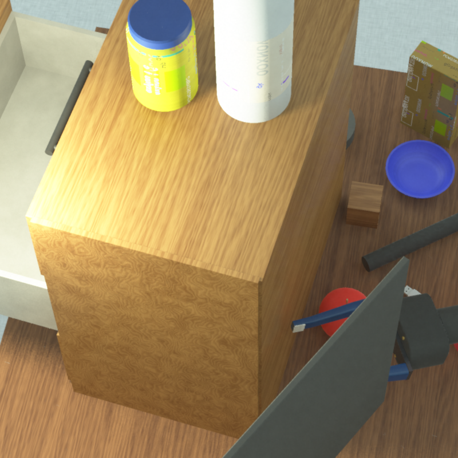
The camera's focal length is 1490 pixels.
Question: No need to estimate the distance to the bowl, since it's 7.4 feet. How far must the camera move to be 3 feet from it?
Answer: 4.4 feet

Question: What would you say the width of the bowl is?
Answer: approx. 0.3 feet

